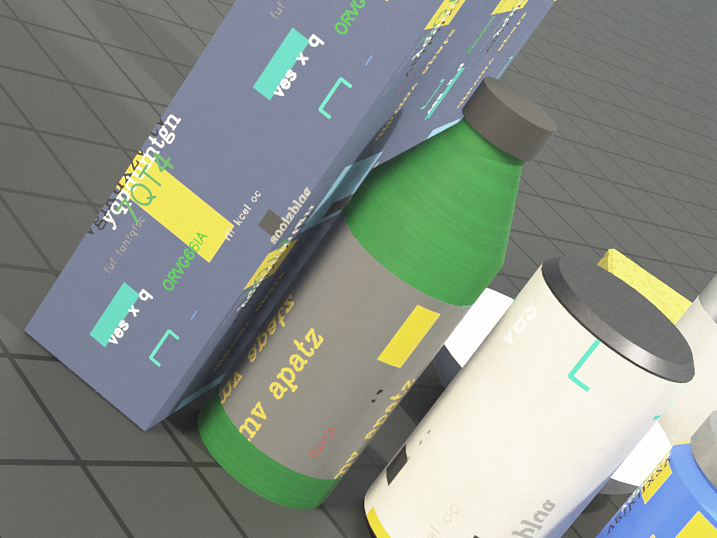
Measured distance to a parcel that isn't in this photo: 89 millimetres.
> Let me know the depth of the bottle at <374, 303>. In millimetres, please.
570 millimetres
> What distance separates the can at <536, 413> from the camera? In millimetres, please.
580 millimetres
